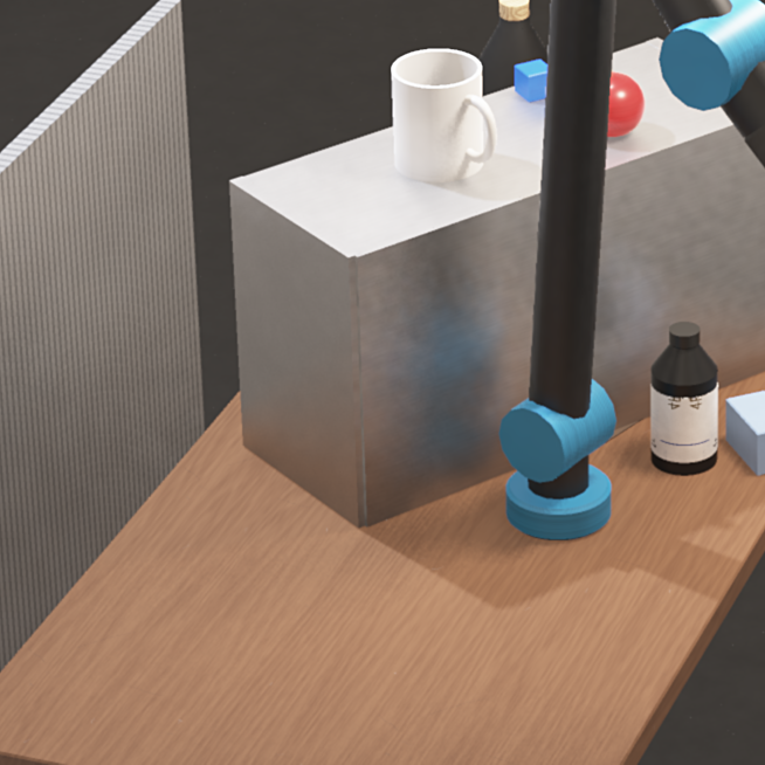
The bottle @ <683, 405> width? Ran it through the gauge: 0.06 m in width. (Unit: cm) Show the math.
True size = 6.0 cm (given)
No estimate is needed, so the answer is 6.0 cm.
